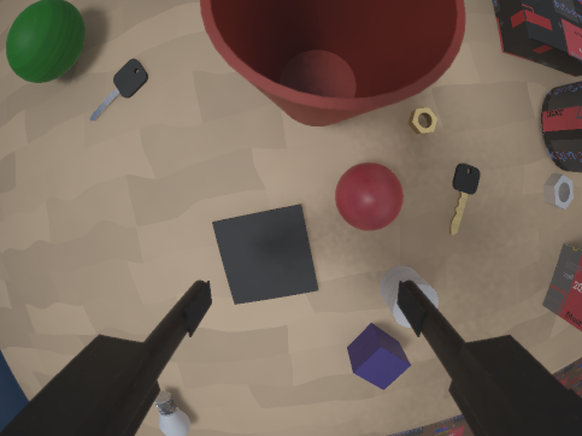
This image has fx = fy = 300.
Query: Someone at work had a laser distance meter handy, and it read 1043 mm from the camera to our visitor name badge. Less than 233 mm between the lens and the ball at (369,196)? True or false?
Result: True
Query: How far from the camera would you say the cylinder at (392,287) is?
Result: 174 mm
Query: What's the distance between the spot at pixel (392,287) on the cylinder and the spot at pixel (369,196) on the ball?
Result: 64 mm
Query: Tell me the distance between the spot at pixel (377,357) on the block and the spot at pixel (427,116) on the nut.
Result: 161 mm
